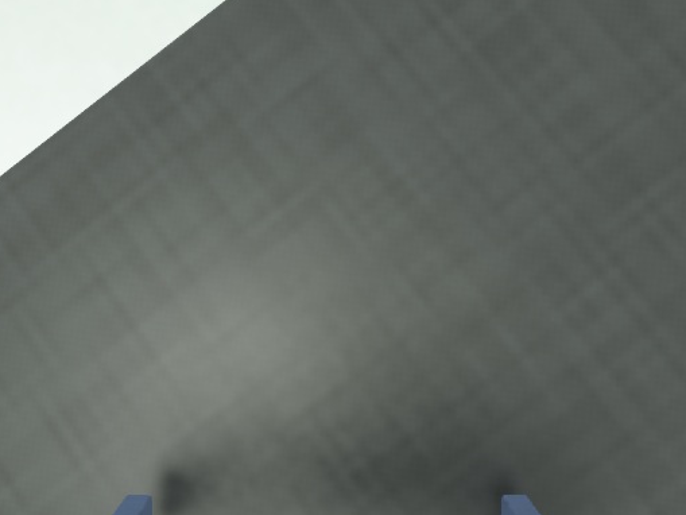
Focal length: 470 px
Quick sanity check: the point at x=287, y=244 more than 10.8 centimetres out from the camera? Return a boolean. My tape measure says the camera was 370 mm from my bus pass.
true
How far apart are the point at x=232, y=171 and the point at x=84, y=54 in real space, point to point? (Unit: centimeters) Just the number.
6.2
